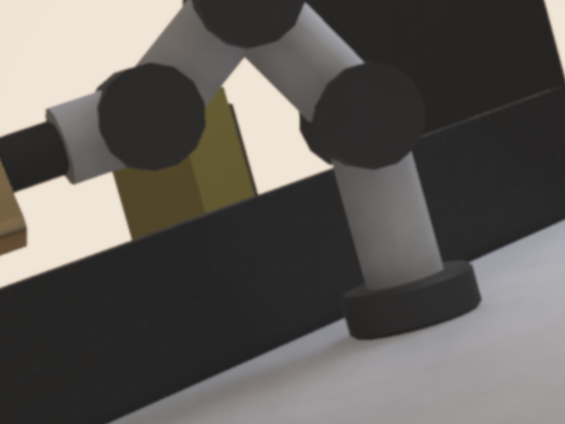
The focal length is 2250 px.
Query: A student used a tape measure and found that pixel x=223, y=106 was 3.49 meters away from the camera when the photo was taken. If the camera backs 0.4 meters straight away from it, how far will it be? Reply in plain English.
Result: That comes to 3.89 meters.
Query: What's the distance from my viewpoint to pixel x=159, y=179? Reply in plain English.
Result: The depth is 3.47 meters.
